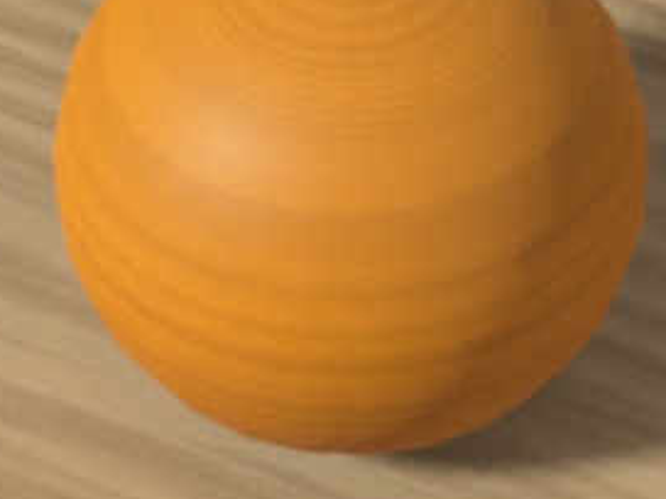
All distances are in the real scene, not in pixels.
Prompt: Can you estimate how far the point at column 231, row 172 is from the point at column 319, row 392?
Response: 2.9 centimeters

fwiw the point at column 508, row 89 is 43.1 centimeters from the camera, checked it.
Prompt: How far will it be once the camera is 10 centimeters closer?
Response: 33.1 centimeters

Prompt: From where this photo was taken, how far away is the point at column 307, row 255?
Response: 42.7 centimeters

